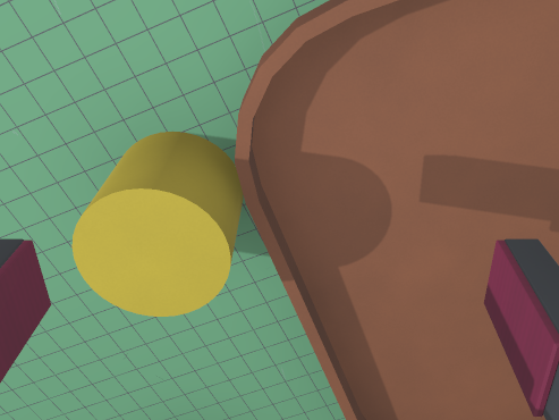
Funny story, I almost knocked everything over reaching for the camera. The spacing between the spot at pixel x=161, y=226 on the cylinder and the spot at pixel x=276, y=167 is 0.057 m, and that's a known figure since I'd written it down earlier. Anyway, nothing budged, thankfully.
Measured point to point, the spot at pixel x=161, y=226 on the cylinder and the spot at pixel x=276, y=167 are 0.057 m apart.
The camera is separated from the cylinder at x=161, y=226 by 0.177 m.
